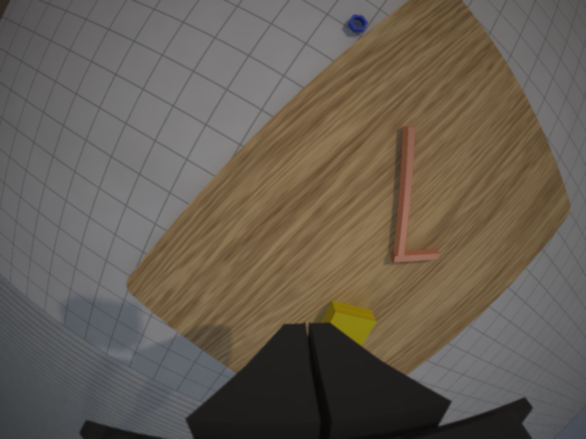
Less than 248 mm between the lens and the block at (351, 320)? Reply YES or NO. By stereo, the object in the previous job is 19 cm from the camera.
YES

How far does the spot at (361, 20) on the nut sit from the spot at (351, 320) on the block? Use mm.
183 mm

